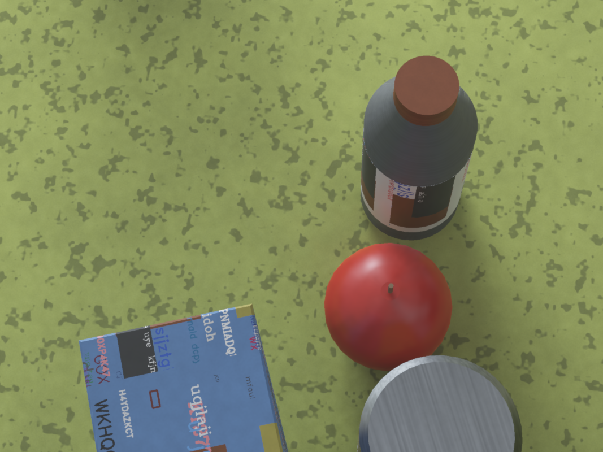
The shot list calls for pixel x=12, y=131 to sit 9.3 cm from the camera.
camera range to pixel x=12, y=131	74.5 cm
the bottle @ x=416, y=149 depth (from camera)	60.9 cm
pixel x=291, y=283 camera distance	71.2 cm
